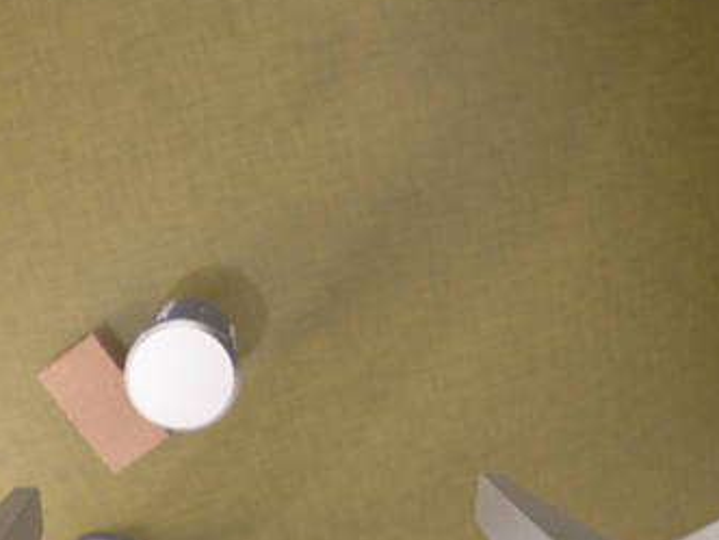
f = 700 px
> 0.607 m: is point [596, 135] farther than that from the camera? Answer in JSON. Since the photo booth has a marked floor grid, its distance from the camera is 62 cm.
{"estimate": true}
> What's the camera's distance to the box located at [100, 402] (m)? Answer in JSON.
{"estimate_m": 0.525}
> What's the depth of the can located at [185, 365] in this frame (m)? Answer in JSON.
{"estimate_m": 0.453}
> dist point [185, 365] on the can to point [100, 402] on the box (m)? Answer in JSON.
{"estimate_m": 0.122}
